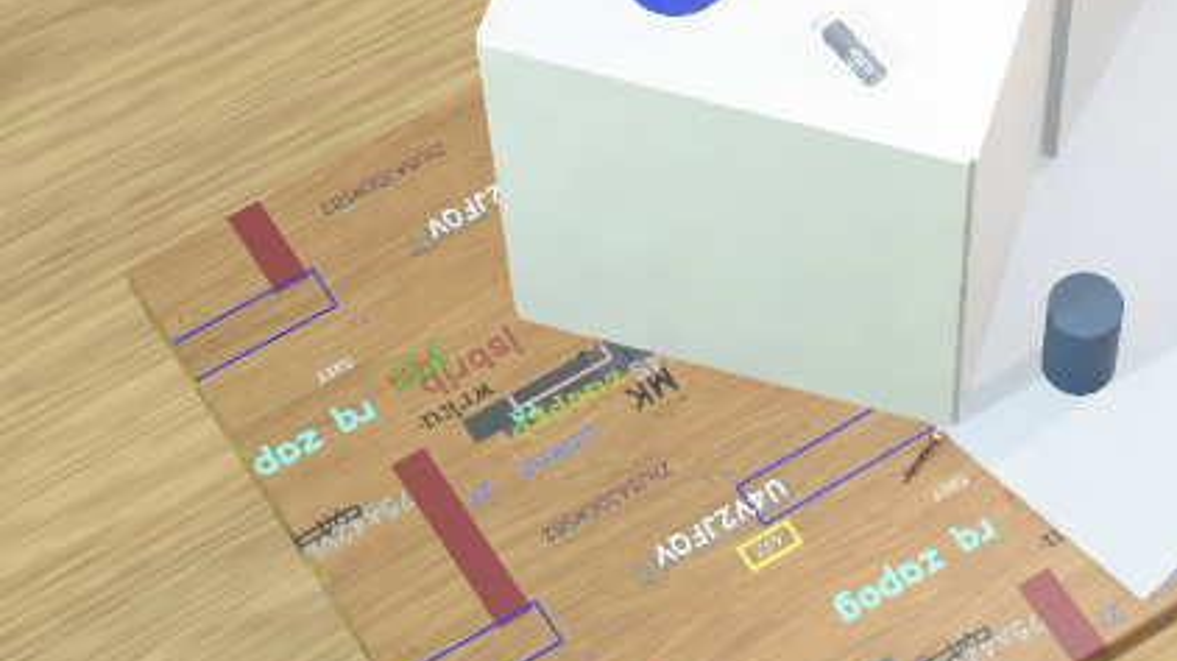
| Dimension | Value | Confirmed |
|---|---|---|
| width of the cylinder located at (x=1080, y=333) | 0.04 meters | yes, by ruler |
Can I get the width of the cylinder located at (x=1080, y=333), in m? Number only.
0.04

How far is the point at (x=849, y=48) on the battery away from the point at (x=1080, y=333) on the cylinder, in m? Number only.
0.26

